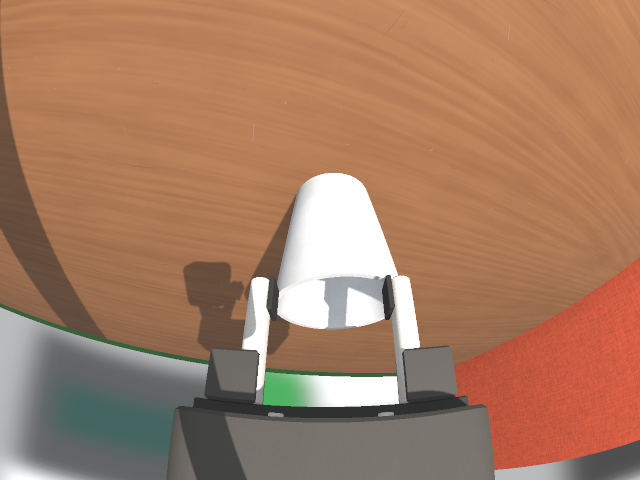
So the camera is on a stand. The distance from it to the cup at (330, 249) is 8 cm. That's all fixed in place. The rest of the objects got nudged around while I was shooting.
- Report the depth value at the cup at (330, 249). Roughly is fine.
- 8 cm
